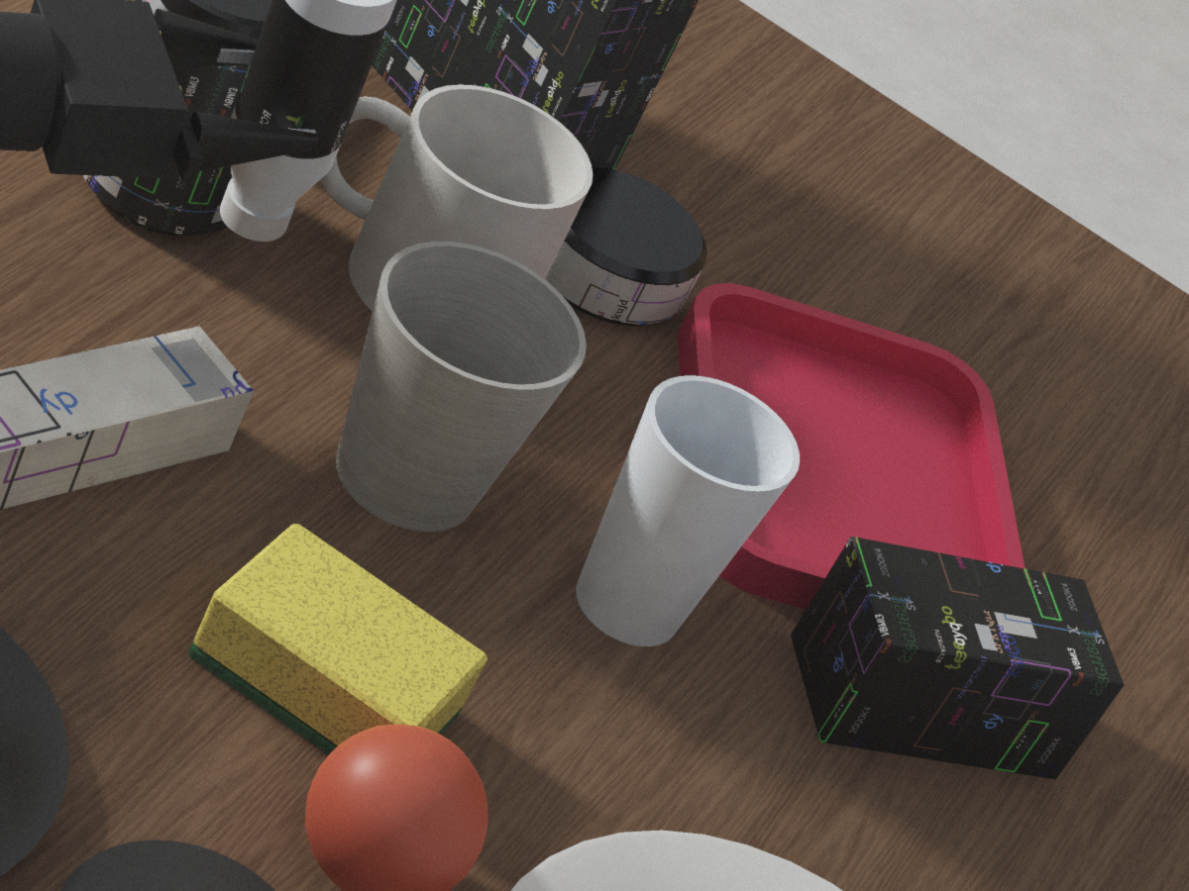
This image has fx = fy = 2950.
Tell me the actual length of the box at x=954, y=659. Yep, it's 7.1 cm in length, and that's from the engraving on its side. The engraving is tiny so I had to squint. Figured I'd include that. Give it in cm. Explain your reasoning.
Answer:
Physical size ≈ 7.1 cm (your figure)
No estimate is needed, so the answer is 7.1 cm.
